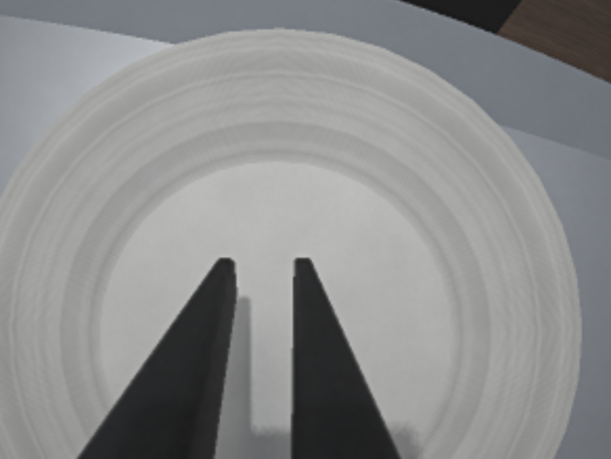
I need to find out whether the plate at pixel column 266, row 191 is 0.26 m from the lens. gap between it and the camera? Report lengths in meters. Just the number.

0.232

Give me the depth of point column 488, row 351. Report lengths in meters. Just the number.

0.222

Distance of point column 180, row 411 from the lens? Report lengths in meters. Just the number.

0.103

